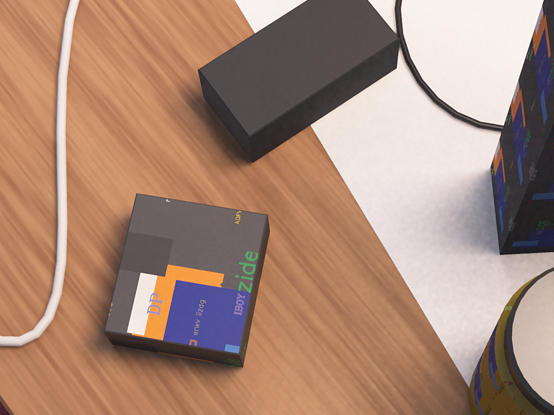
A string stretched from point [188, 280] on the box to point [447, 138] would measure 0.174 m.
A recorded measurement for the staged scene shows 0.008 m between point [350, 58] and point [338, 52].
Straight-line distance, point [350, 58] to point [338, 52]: 0.008 m.
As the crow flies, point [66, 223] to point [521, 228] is 0.265 m.
